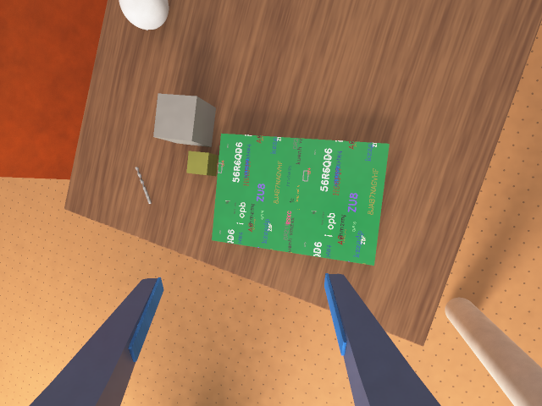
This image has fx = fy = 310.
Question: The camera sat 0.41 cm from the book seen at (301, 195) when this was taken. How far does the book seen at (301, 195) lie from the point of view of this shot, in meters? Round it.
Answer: It looks closer to 0.41 metres, so I'd double-check that 0.41 cm.

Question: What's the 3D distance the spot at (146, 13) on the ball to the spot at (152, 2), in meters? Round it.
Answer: 0.02 metres.

